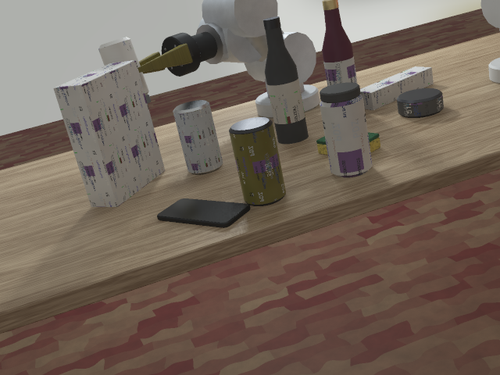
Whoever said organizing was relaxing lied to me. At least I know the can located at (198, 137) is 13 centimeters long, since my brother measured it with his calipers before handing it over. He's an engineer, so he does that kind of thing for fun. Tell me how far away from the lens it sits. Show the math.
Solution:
True size = 13.0 cm, as given
Opposite edges: (189, 101), (207, 172)
Size in pixels = √((207 − 189)² + (172 − 101)²) = 73 px
Focal length ≈ 640 px
Depth = focal length × true size ÷ size in pixels = 640 × 13.0 ÷ 73 = 114.0 cm
